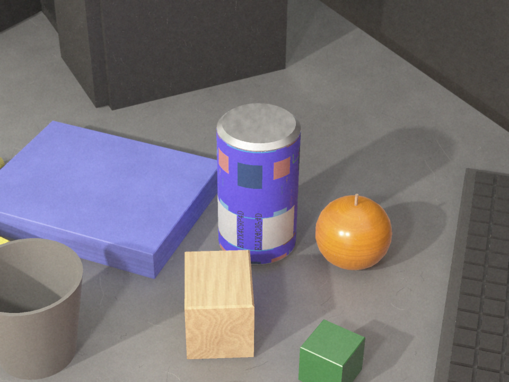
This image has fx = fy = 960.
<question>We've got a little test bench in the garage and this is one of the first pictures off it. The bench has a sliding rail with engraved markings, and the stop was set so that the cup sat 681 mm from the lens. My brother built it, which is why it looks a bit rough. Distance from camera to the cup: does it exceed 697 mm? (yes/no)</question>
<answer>No.</answer>
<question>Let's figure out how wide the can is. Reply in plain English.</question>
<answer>60 mm</answer>
